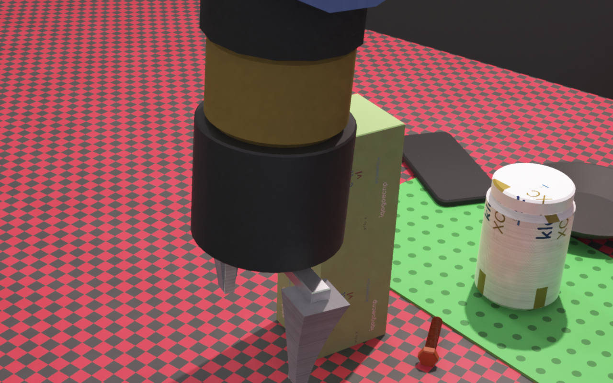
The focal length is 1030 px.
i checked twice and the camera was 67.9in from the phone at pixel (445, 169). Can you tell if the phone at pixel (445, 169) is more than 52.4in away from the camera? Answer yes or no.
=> yes
